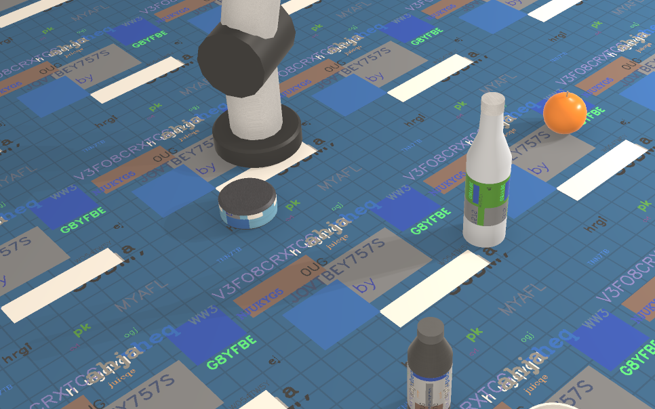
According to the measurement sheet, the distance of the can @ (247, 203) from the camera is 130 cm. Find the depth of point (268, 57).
130.6 cm.
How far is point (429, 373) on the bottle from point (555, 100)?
54.8 cm.
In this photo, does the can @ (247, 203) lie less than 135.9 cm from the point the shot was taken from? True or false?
True.
